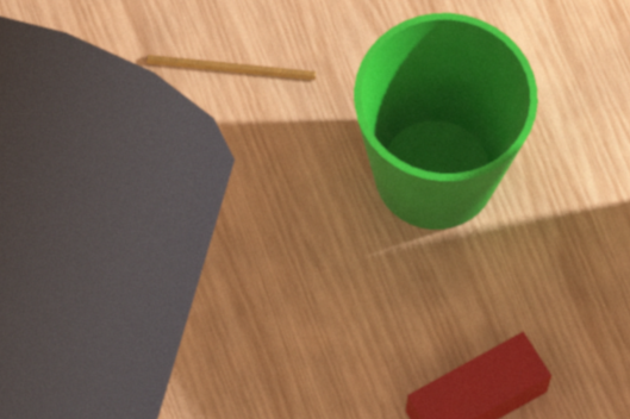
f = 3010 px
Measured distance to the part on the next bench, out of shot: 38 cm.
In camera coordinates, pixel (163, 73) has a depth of 125 cm.
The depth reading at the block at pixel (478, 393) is 118 cm.
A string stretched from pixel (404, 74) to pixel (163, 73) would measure 11 cm.
